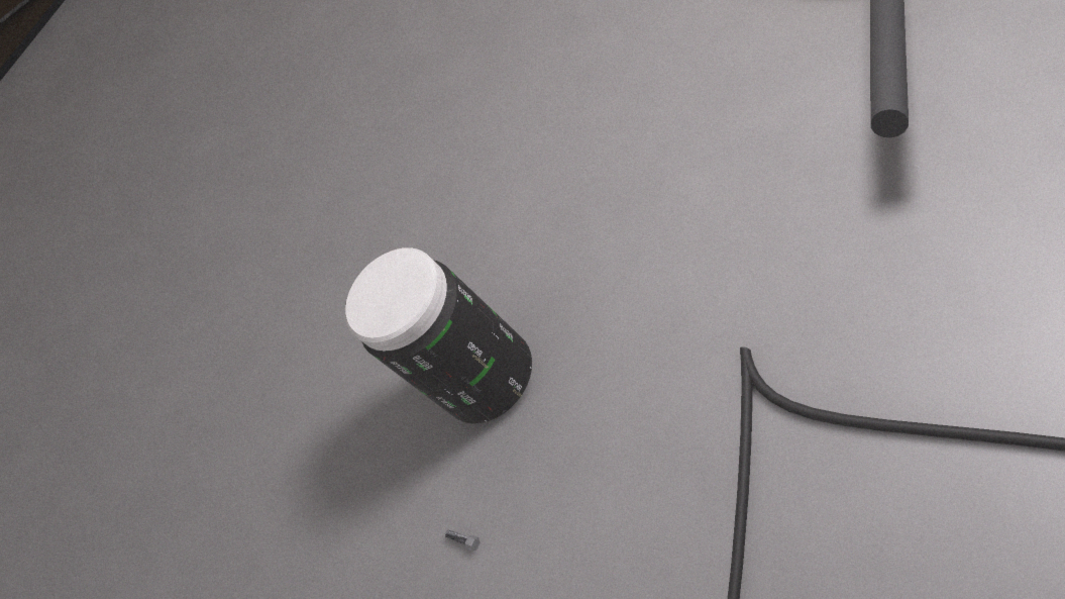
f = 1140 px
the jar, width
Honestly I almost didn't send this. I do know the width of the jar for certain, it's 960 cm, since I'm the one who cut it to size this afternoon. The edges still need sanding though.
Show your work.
960 cm can't be right, so I'll go by the picture.
Depth ≈ 67.8 cm
Endpoints: (401, 376), (477, 295)
Span in the image = √((477 − 401)² + (376 − 295)²) = 111 px
Real span = depth × span in the image ÷ focal length = 67.8 × 111 ÷ 1140 = 6.6 cm
